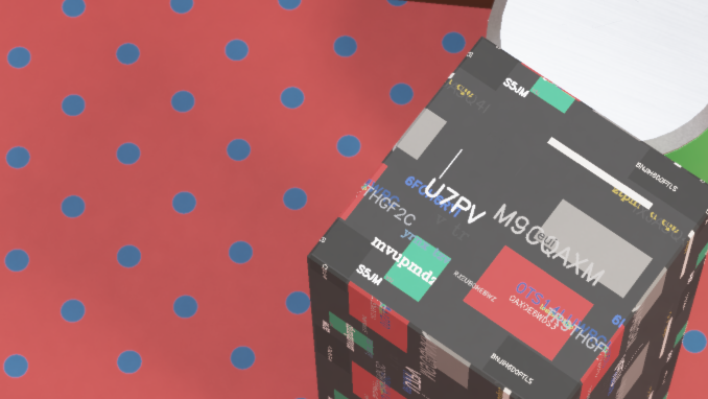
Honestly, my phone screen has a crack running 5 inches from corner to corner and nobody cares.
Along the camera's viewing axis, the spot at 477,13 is 37 inches out.
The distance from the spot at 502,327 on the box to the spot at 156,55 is 11 inches.
